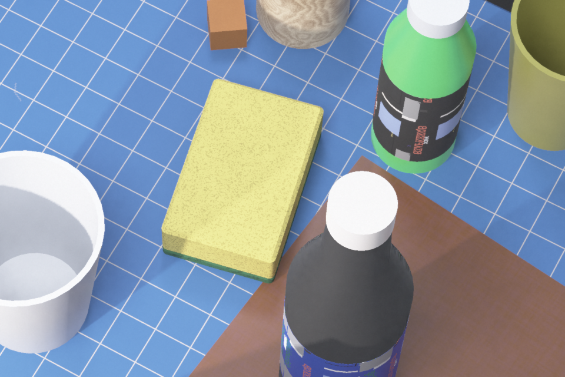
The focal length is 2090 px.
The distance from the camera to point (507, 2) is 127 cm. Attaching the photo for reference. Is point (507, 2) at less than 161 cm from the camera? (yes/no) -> yes
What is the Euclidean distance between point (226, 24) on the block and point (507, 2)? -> 46 cm
